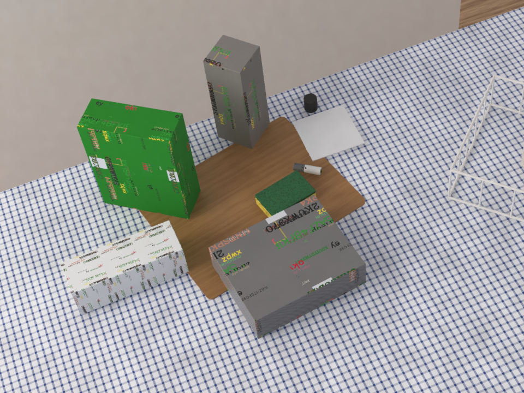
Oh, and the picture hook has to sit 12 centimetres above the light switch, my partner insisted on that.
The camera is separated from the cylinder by 187 centimetres.
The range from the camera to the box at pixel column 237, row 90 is 173 centimetres.
